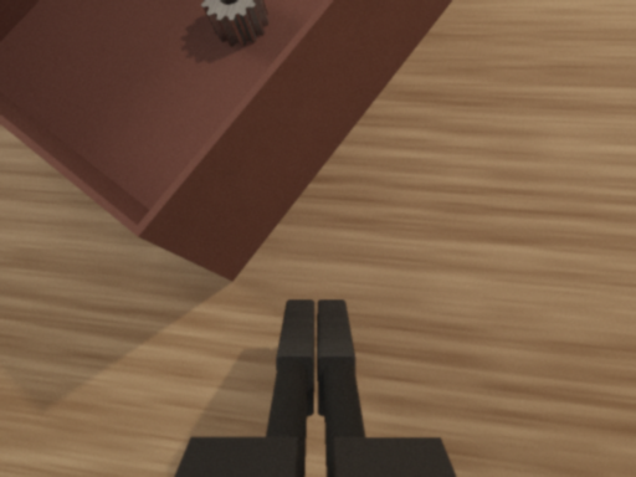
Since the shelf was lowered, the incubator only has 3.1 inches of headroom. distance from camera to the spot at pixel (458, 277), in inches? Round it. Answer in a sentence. Relative to the camera, the spot at pixel (458, 277) sits at a depth of 7 inches.
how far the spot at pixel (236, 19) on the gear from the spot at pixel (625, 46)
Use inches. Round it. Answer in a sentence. The vector from the spot at pixel (236, 19) on the gear to the spot at pixel (625, 46) has a length of 6 inches.
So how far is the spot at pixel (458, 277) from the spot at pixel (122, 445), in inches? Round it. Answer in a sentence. The 3D distance between the spot at pixel (458, 277) and the spot at pixel (122, 445) comes to 6 inches.
